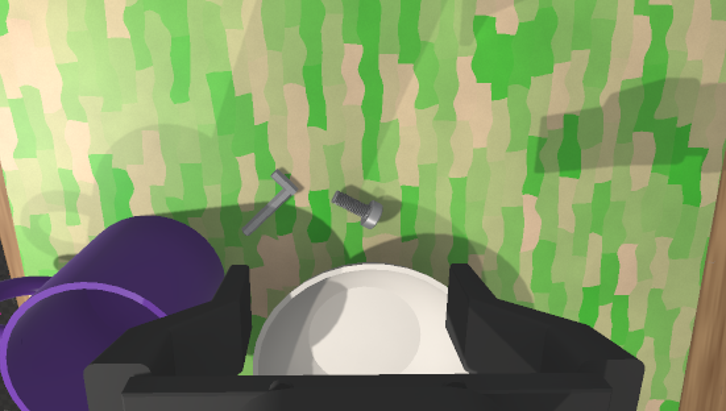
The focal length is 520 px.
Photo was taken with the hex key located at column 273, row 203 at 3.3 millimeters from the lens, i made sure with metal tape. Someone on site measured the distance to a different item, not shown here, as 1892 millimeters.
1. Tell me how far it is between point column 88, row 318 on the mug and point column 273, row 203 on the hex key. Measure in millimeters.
About 124 millimeters, straight-line.
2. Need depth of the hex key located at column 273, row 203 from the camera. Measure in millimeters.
3.3 millimeters can't be right. It looks like about 278 millimeters.
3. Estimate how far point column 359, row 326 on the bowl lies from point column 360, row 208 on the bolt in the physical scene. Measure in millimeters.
Looks like 75 millimeters.
